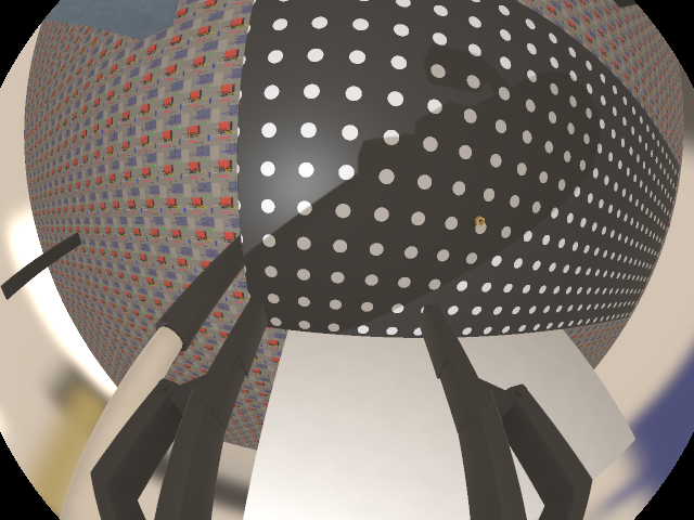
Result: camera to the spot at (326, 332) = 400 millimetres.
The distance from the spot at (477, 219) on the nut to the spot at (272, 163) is 283 millimetres.
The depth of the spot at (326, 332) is 400 millimetres.
